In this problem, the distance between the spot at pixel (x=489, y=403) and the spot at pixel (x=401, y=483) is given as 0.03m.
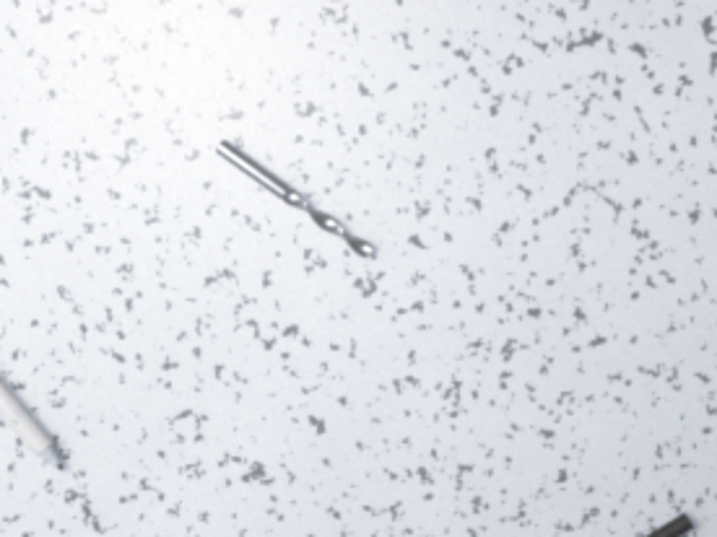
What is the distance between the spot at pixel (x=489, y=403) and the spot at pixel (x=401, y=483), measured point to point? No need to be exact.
It comes to 0.03m.
